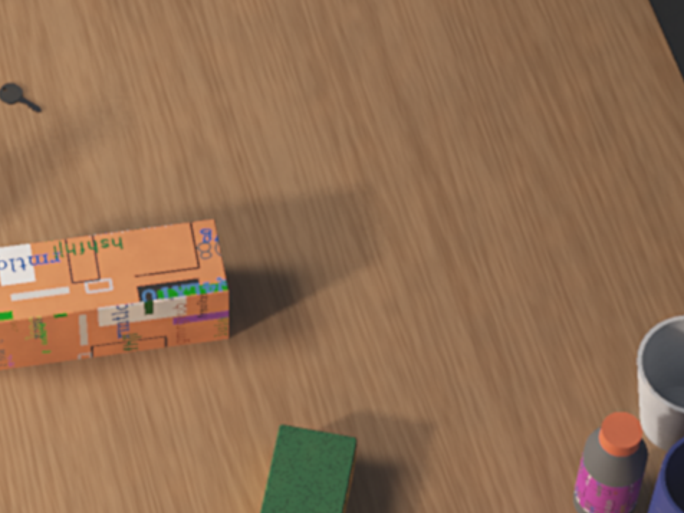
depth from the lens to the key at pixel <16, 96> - 2.32 m
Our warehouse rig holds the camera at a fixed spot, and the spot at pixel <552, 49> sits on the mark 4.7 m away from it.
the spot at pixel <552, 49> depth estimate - 4.7 m
